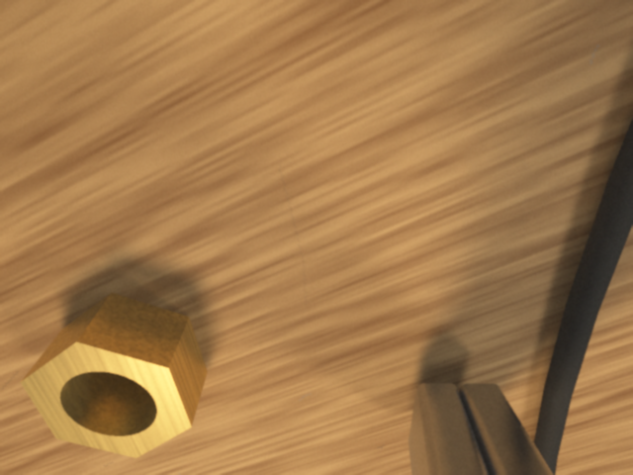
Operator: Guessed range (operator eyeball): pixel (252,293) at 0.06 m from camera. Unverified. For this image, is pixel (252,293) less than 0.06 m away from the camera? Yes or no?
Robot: No
